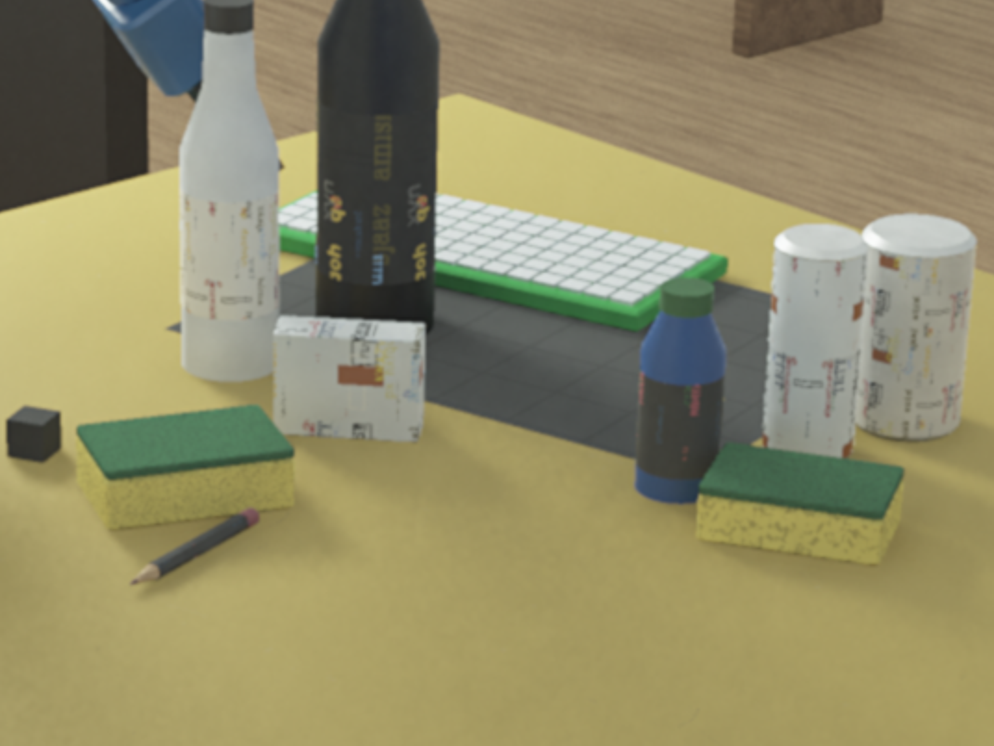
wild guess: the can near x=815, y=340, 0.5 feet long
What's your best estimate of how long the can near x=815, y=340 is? Roughly 0.4 feet.
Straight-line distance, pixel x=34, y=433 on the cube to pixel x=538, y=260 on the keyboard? Just about 1.4 feet.
